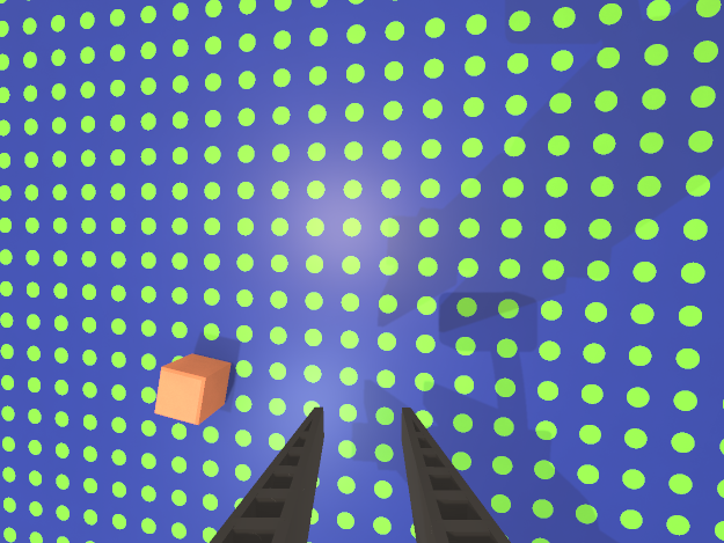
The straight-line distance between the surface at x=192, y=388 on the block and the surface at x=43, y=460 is 0.18 meters.
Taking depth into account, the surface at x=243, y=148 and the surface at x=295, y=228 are 0.07 meters apart.
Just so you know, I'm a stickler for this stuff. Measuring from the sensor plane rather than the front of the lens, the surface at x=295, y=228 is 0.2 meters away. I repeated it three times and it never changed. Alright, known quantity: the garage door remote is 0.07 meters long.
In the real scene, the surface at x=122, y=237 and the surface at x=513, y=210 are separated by 0.27 meters, point to point.
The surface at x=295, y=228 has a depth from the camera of 0.2 meters.
